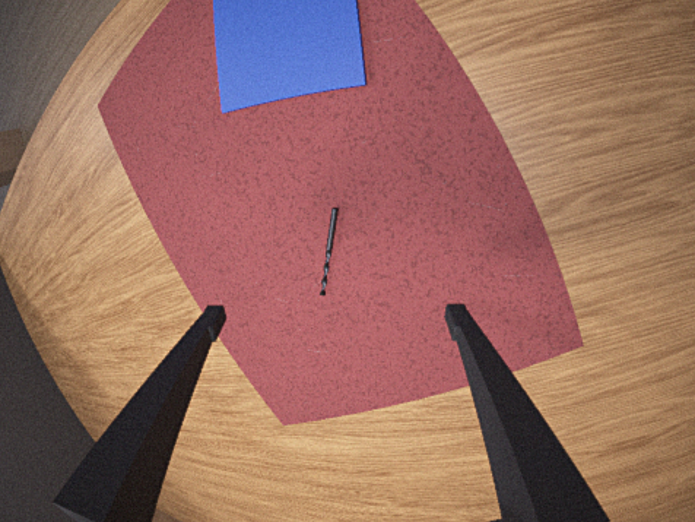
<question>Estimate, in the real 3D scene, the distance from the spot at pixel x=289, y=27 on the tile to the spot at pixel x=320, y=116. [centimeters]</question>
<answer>6.2 cm</answer>
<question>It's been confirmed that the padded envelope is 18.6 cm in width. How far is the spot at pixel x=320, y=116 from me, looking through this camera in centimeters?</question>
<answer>19.7 cm</answer>
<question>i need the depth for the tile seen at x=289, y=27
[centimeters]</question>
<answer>17.8 cm</answer>
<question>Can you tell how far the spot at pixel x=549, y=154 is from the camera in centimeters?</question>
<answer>16.1 cm</answer>
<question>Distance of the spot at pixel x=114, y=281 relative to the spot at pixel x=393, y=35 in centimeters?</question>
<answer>37 cm</answer>
